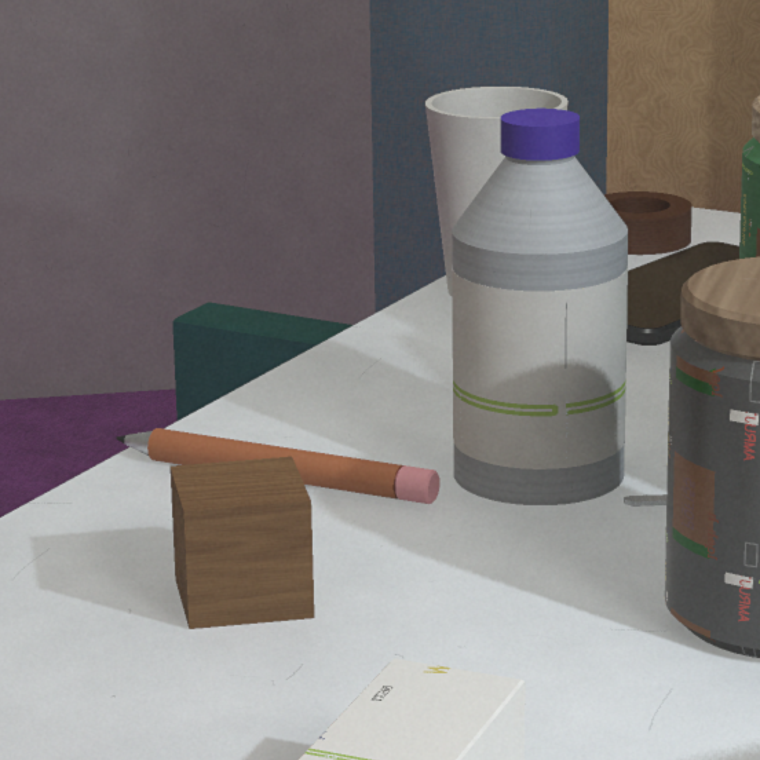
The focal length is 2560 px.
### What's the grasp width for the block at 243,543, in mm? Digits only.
48

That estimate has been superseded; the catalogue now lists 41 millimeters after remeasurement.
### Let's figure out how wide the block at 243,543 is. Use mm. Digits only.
41

